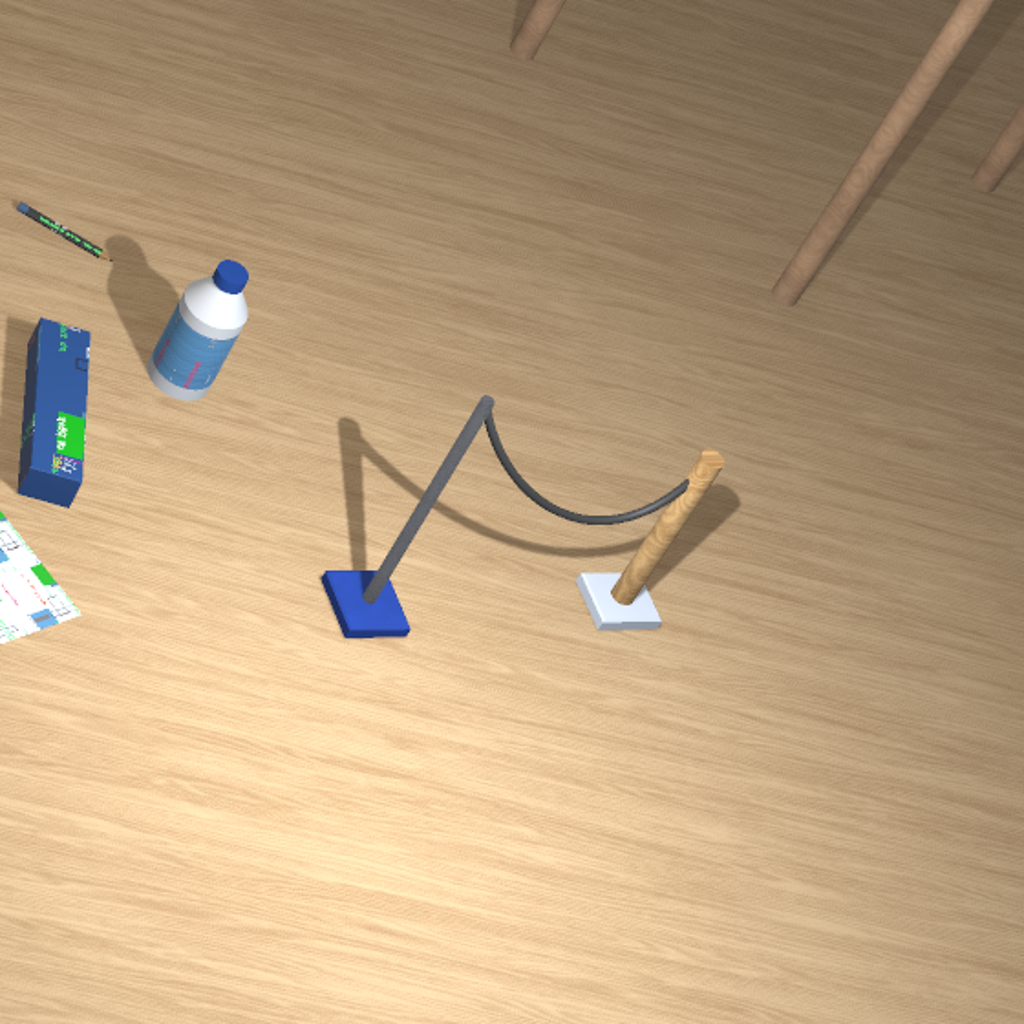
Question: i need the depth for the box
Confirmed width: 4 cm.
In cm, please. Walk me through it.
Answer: Real span = 4.0 cm (your figure)
Edge pixels: (24, 411), (85, 415)
Span in pixels = √((85 − 24)² + (415 − 411)²) = 61 px
Focal length ≈ 4460 px
Distance from the camera = focal length × real span ÷ span in pixels = 4460 × 4.0 ÷ 61 = 292.5 cm
